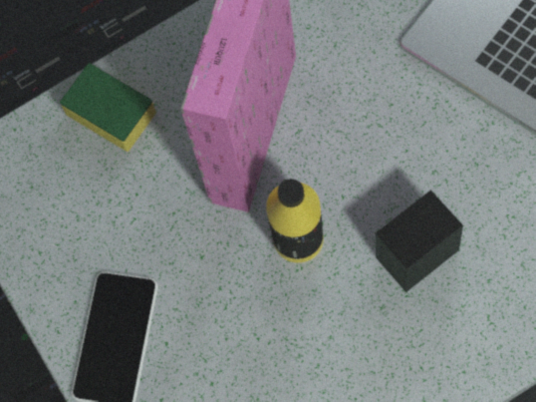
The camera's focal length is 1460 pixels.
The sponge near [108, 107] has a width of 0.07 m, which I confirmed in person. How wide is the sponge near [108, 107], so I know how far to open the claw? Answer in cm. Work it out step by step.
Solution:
True size = 7.0 cm (your figure)
There's nothing to calculate: the width is 7.0 cm.
